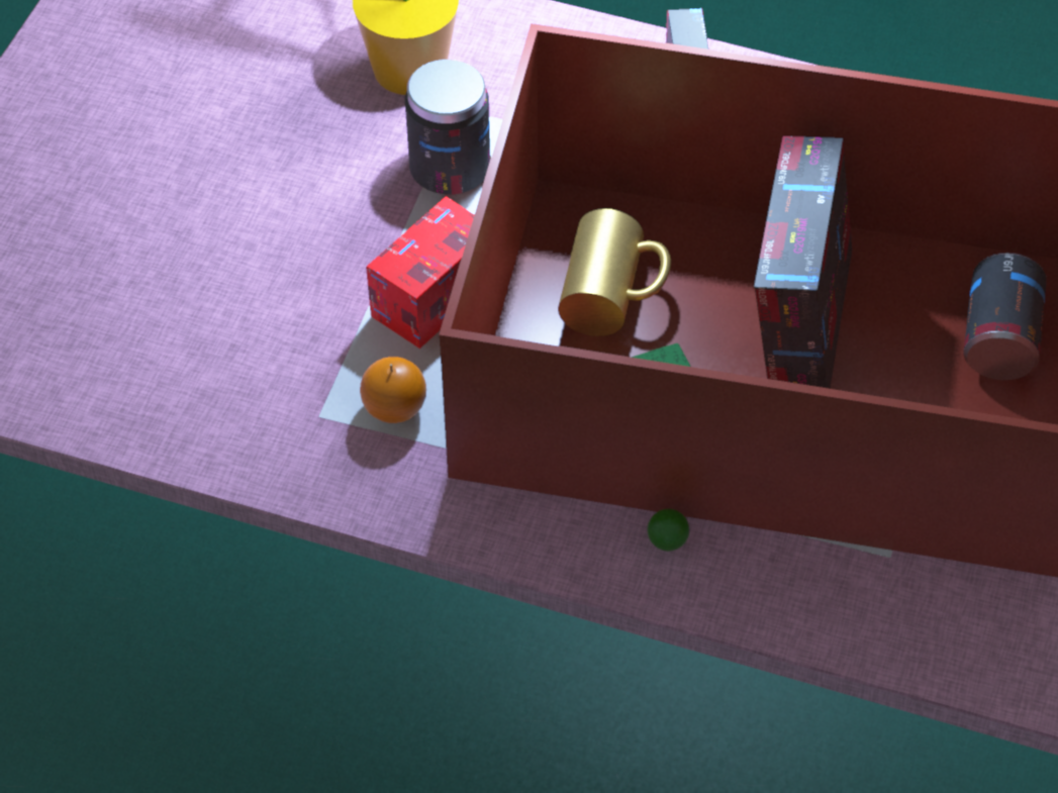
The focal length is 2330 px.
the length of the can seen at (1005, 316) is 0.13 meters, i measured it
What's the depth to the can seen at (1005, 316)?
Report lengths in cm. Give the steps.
Actual size = 13.0 cm, as given
Opposite edges: (999, 379), (1011, 253)
Size in pixels = sqrt((1011 - 999)^2 + (379 - 253)^2) = 127 px
Depth = focal length * actual size / size in pixels = 2330 * 13.0 / 127 = 238.5 cm
